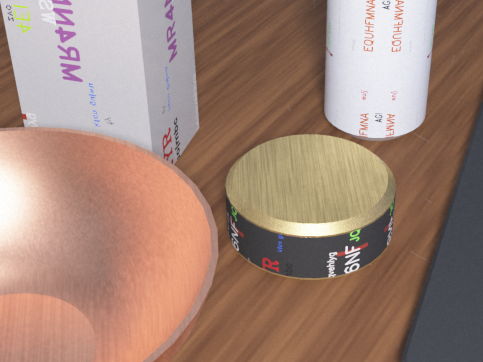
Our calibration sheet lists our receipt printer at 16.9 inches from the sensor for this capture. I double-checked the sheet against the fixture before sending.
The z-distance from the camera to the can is 17.4 inches.
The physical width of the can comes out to 3.2 inches.
